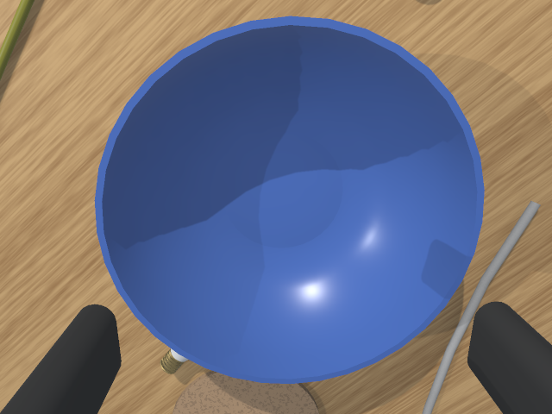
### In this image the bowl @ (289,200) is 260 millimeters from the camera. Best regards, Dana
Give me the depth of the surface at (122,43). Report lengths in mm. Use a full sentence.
The z-distance from the camera to the surface at (122,43) is 230 millimeters.

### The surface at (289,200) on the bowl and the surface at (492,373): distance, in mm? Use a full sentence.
The Euclidean distance from the surface at (289,200) on the bowl to the surface at (492,373) measures 166 millimeters.

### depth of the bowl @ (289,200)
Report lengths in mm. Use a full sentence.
Seen from the camera, the bowl @ (289,200) lies at a depth of 260 millimeters.

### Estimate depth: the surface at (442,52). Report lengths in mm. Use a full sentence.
The scene depth at the surface at (442,52) is 241 millimeters.

